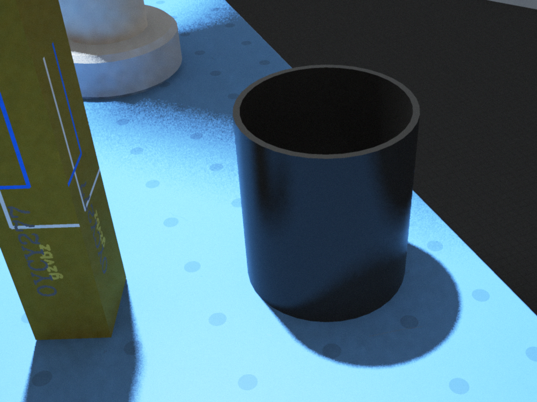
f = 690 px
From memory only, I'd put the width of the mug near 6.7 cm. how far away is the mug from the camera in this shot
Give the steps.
Physical span: about 7.8 cm
Opposite edges: (239, 187), (411, 199)
Span in pixels = sqrt((411 - 239)^2 + (199 - 187)^2) = 172 px
Depth = focal length * physical span / span in pixels = 690 * 7.8 / 172 = 31.3 cm
